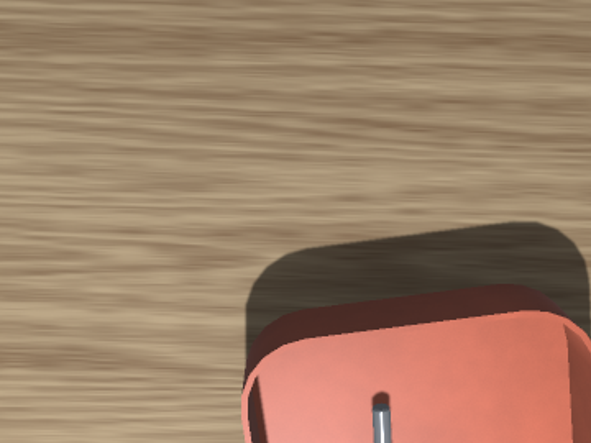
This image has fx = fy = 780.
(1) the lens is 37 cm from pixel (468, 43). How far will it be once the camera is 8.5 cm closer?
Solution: 28.5 cm
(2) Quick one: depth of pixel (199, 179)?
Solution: 38.3 cm
